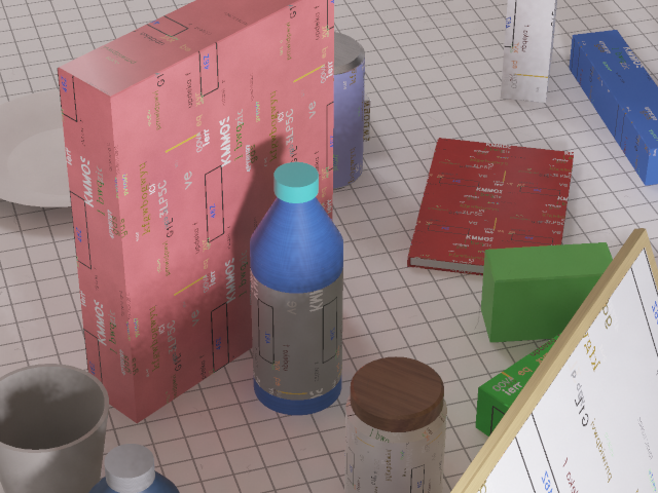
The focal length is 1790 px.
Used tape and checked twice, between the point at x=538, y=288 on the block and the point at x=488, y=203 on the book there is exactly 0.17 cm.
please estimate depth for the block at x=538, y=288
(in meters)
Approximately 1.328 m.
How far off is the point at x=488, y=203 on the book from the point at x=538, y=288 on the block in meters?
About 0.17 m, going by the photo. Is 0.17 cm a typo?
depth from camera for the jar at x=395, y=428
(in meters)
Approximately 1.146 m.
